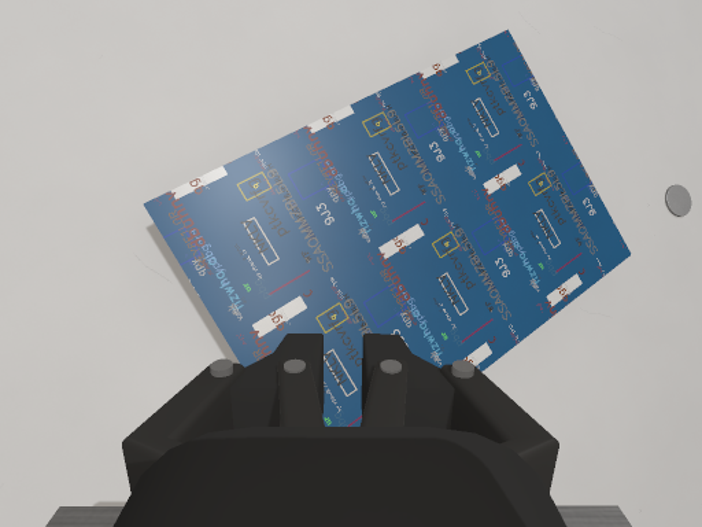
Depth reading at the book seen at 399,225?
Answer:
The book seen at 399,225 sits about 23cm away.
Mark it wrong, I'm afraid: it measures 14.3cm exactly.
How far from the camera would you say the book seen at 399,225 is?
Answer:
Depth: 14.3cm.
